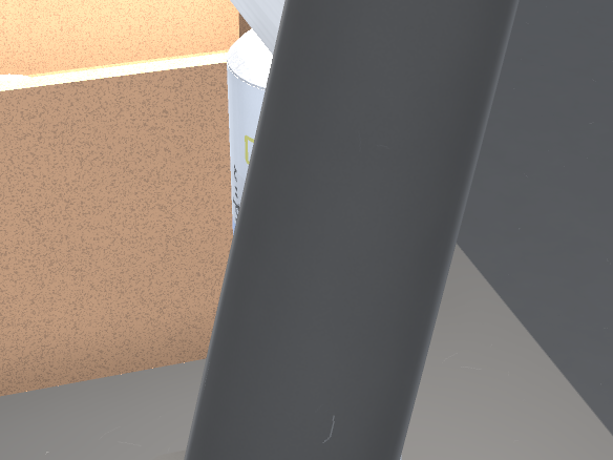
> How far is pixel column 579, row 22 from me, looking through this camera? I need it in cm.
It's roughly 348.7 centimeters from the lens.
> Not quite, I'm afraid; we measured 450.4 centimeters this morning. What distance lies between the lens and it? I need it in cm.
The stated value is 450.4 centimeters.
